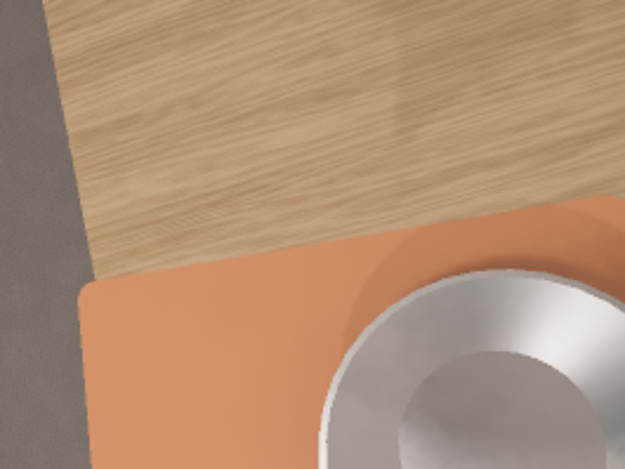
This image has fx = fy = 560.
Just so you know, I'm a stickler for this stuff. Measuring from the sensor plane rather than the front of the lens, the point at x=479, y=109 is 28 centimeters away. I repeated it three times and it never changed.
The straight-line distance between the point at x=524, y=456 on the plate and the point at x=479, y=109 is 16 centimeters.
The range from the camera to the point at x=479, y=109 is 28 centimeters.
